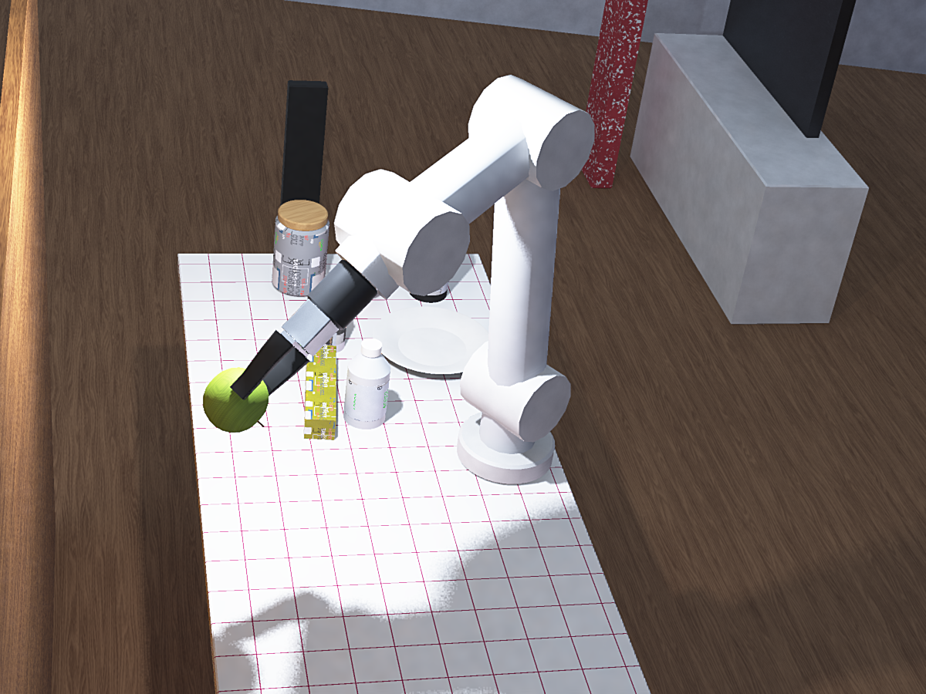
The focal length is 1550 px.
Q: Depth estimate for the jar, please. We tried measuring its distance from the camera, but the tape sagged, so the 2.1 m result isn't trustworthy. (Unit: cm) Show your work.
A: Real span ≈ 8.5 cm
Opposite edges: (274, 246), (326, 249)
Apparent span = sqrt((326 - 274)^2 + (249 - 246)^2) = 52 px
Depth = focal length * real span / apparent span = 1550 * 8.5 / 52 = 253.4 cm
